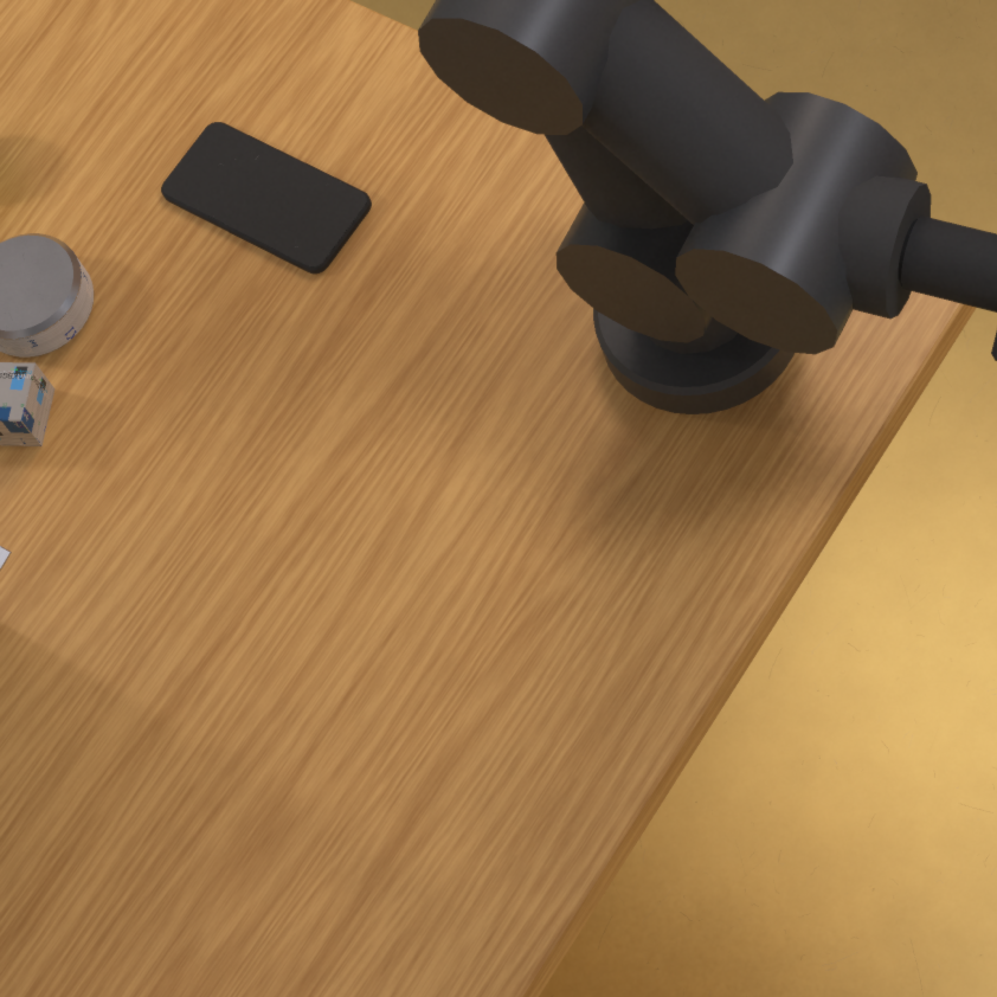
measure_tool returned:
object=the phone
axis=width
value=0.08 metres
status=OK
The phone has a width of 0.08 metres.
